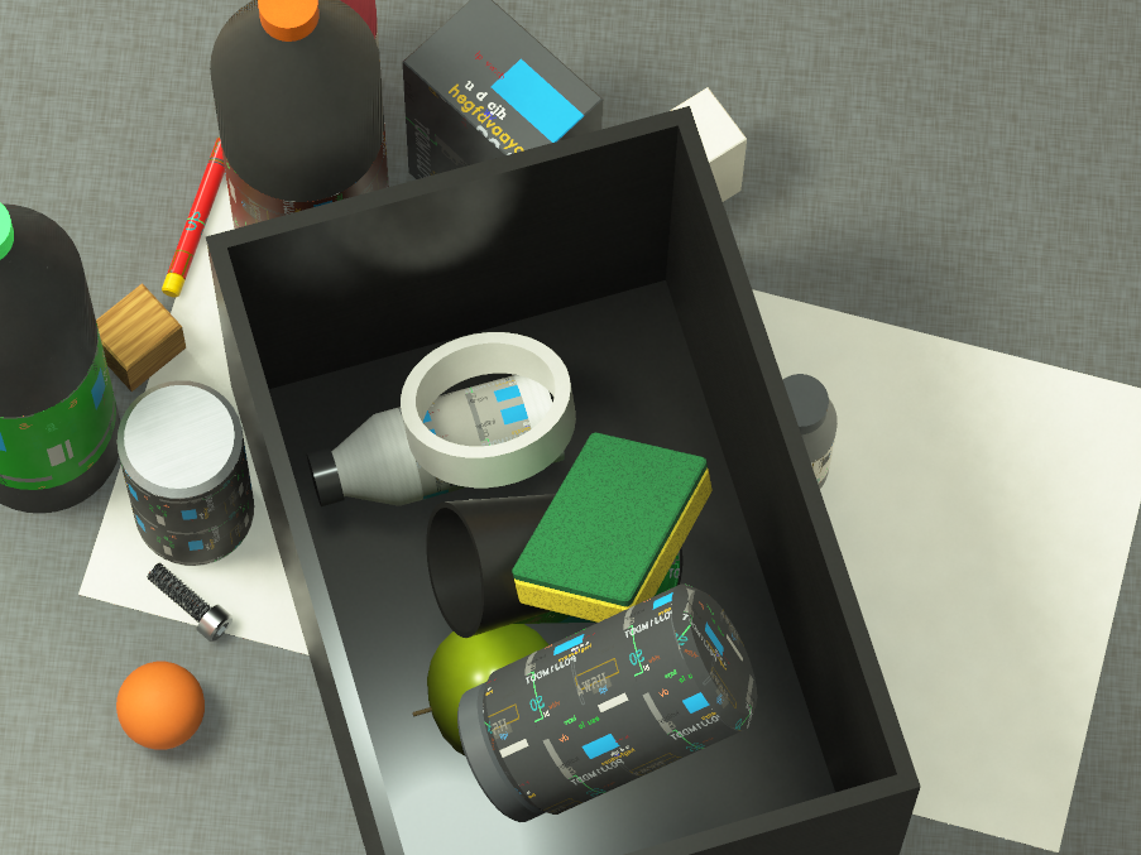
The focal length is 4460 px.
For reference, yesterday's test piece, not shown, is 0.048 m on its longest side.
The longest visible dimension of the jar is 0.15 m.
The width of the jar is 0.08 m.
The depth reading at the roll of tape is 2.37 m.
